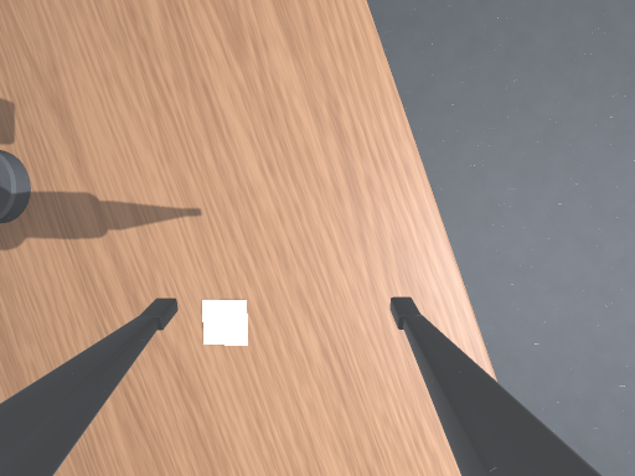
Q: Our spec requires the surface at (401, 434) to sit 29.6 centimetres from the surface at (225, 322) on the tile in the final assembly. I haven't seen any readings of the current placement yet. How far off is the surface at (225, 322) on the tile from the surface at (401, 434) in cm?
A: 23.2 centimetres.
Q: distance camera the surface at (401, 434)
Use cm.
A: 35.8 centimetres.
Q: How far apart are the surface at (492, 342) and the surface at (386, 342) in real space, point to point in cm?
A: 76.8 centimetres.
